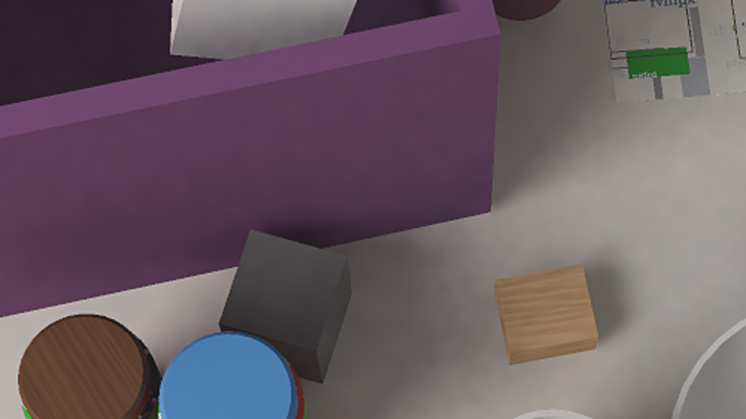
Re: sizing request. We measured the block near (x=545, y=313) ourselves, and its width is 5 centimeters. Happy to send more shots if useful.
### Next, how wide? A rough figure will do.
5 centimeters

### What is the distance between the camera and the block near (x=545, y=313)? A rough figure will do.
approximately 123 centimeters

